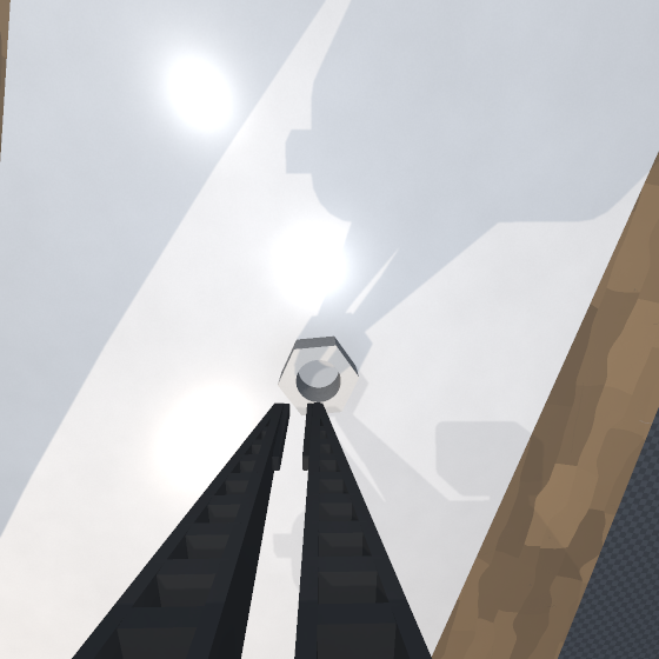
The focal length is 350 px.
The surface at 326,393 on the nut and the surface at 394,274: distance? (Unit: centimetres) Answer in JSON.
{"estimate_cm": 6.5}
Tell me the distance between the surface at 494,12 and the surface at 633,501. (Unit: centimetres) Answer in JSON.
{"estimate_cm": 169.1}
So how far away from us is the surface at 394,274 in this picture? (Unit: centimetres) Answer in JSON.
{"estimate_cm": 16.4}
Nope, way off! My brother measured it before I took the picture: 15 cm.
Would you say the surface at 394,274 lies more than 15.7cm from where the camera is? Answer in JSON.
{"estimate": false}
